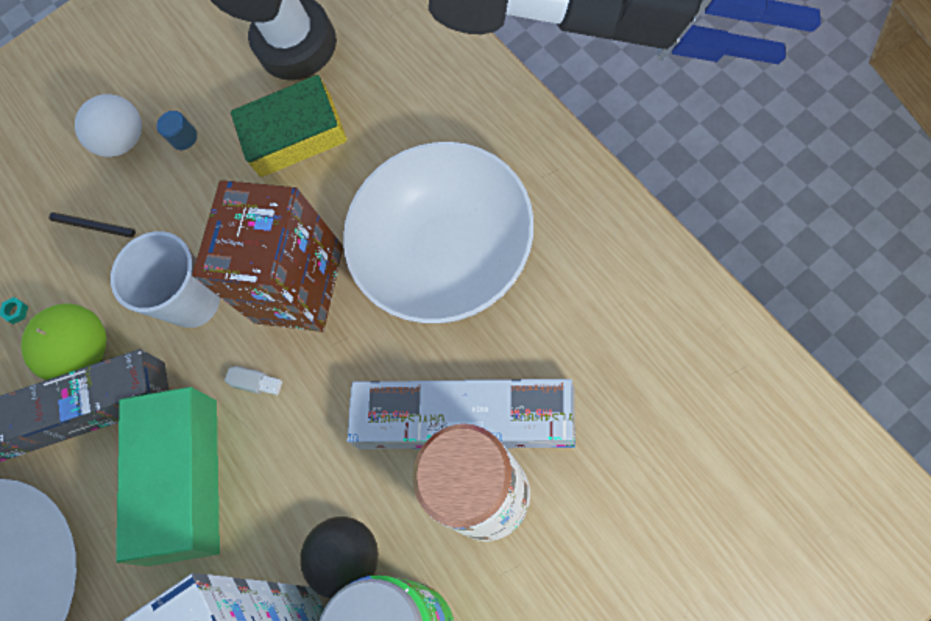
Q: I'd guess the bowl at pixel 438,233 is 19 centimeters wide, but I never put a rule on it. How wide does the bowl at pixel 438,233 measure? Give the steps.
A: Depth ~ 82.2 cm
Endpoints: (345, 232), (532, 232)
Apparent size = 532 - 345 = 187 px
Focal length ~ 1000 px
Real size = depth * apparent size / focal length = 82.2 * 187 / 1000 = 15.4 cm
